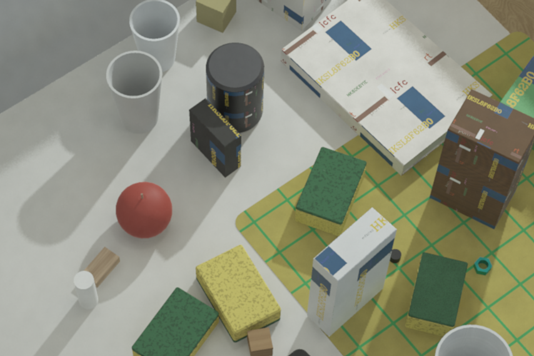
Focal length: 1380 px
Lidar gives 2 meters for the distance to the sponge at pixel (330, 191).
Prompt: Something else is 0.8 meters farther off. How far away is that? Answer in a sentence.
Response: It works out to 2.8 meters.

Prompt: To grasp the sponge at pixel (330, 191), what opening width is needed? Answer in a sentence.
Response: Measured across, the sponge at pixel (330, 191) comes to 0.07 meters.

